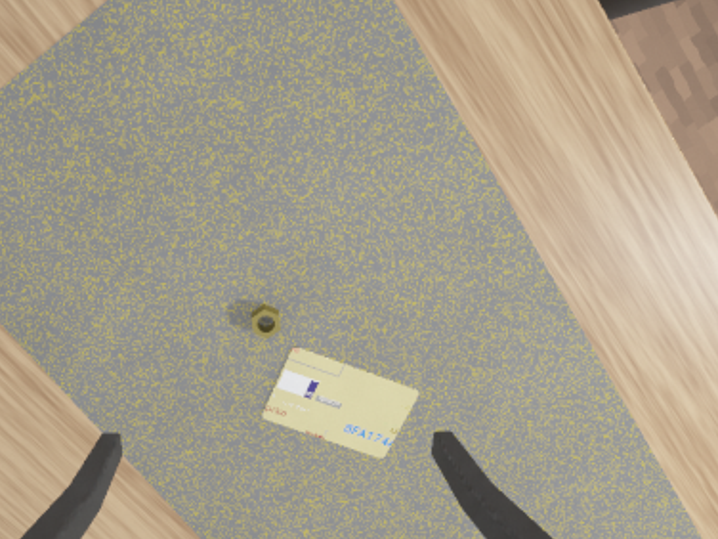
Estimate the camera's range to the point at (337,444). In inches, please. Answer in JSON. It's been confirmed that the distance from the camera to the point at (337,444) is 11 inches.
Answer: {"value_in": 11}
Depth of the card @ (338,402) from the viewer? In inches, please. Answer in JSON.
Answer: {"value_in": 10.6}
